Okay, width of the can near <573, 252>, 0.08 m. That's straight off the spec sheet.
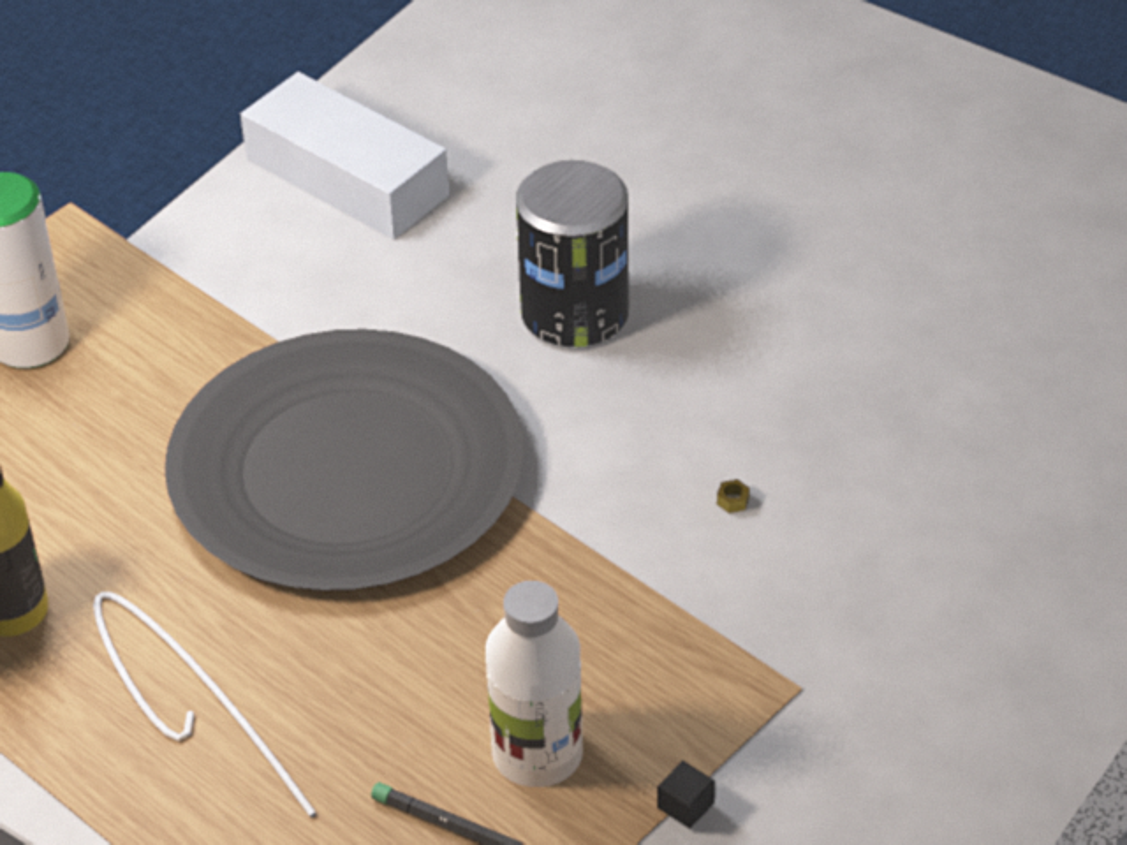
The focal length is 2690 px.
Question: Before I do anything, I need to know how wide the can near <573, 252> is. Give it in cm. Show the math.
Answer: Physical size = 8.0 cm (from the question)
Answer: 8.0 cm
